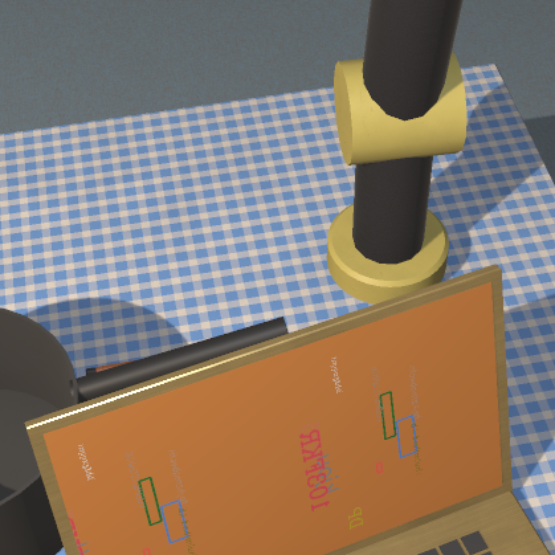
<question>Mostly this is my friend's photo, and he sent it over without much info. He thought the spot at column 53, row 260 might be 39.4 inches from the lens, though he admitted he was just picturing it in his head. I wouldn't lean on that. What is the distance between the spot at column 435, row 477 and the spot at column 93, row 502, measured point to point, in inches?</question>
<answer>10.7 inches.</answer>
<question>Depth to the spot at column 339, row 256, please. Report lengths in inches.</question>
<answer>43.5 inches.</answer>
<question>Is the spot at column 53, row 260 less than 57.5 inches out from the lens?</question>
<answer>Yes.</answer>
